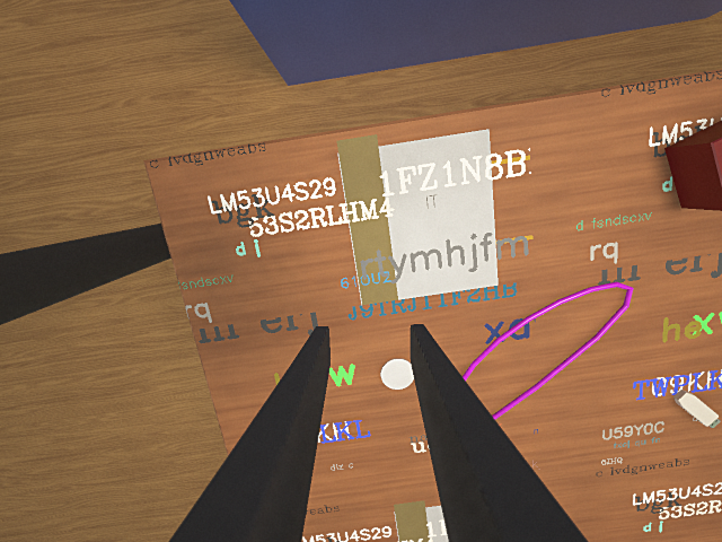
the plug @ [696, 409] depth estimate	250 mm
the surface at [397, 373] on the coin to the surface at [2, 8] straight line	1291 mm
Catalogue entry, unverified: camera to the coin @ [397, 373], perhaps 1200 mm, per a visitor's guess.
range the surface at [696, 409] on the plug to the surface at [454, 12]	680 mm
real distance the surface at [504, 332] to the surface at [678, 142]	153 mm
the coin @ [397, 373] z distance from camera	245 mm
